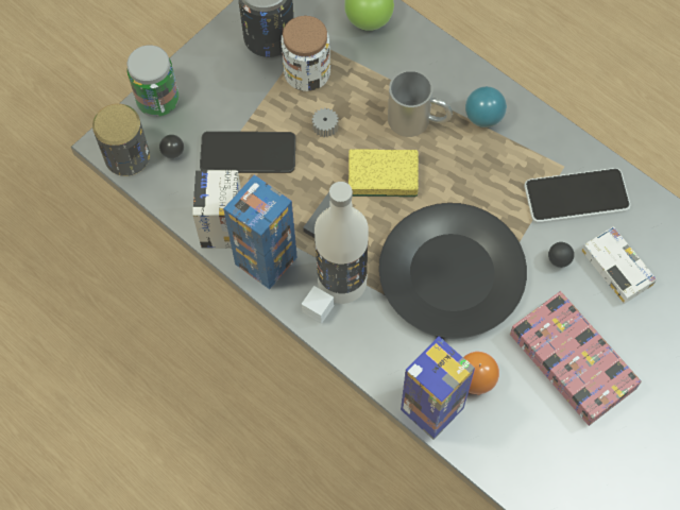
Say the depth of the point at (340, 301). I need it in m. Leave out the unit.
1.9
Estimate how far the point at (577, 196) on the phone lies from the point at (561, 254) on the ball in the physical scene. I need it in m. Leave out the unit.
0.13
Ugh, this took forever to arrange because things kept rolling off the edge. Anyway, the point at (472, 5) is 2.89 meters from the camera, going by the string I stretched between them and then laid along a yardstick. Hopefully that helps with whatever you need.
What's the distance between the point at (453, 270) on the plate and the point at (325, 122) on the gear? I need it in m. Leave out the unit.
0.32
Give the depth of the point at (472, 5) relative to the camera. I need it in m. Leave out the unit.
2.89
